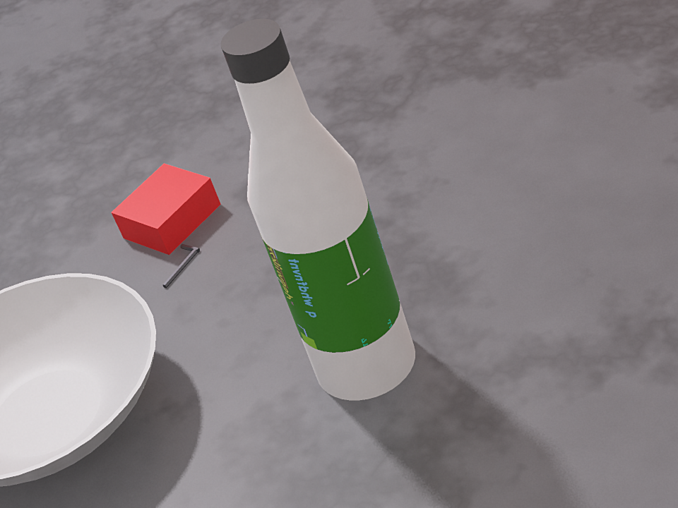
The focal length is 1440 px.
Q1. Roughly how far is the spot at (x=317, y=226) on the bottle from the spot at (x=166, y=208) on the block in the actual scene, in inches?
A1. Roughly 9.9 in in a straight line.

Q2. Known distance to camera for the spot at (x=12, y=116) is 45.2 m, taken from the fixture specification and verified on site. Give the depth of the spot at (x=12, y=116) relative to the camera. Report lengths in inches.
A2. I think there's been a mix-up: it looks like 45.2 in, not 45.2 m.

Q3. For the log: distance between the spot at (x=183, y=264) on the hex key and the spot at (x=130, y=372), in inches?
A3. About 4.1 in, straight-line.

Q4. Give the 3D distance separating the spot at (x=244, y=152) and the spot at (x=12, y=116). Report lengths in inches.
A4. About 9 in apart.

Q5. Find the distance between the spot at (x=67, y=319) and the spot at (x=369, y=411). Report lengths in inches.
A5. ~8.6 in

